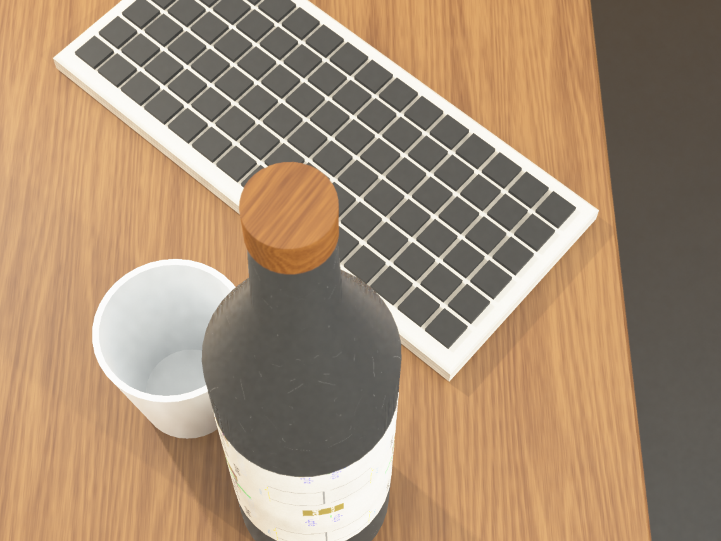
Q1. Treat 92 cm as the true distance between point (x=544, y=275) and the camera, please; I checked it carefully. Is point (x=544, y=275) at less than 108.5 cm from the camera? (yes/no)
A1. Yes.

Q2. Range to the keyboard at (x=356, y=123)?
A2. 95.4 cm.

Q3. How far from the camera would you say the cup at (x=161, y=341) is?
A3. 87.3 cm.

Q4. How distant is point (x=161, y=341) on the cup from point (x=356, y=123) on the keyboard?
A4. 21.7 cm.

